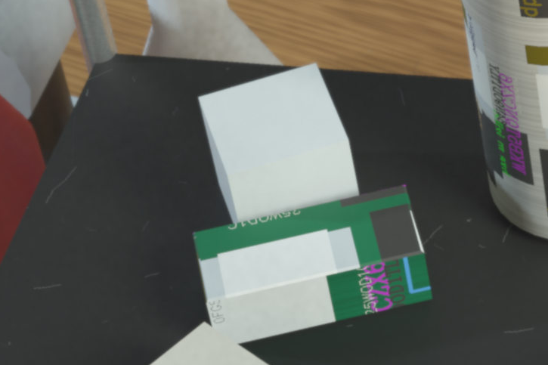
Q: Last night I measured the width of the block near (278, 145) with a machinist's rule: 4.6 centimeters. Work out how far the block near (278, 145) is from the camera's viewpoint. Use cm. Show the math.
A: True span ~ 4.6 cm (given)
Edge pixels: (213, 158), (342, 127)
Apparent span = sqrt((342 - 213)**2 + (158 - 127)**2) = 133 px
Focal length ~ 2940 px
Depth = focal length * true span / apparent span = 2940 * 4.6 / 133 = 101.7 cm
